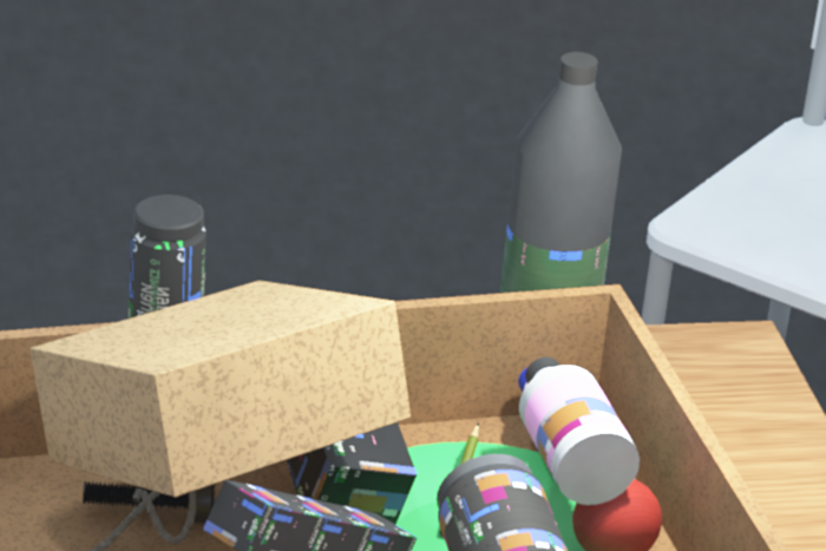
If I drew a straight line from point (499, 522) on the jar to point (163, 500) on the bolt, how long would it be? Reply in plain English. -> In the real scene, point (499, 522) on the jar and point (163, 500) on the bolt are separated by 0.3 m, point to point.
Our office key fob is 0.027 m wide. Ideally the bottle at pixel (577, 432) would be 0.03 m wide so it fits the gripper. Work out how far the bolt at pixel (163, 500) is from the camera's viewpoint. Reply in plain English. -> Measured from the camera, the bolt at pixel (163, 500) is 2.15 m away.
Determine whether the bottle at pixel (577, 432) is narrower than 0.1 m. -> Yes.
